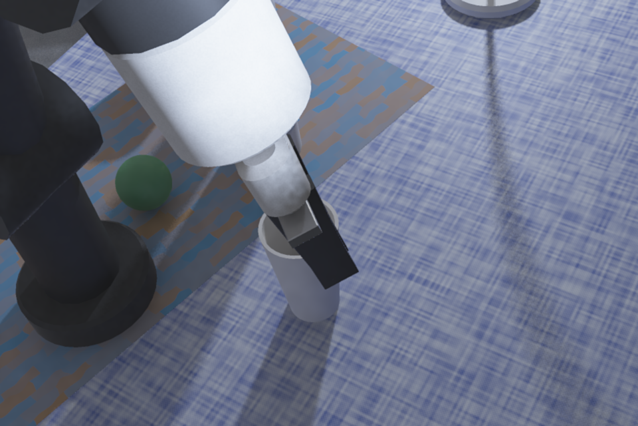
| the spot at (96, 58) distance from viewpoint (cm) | 101.4 |
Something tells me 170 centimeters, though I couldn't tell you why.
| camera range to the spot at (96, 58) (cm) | 101.4 |
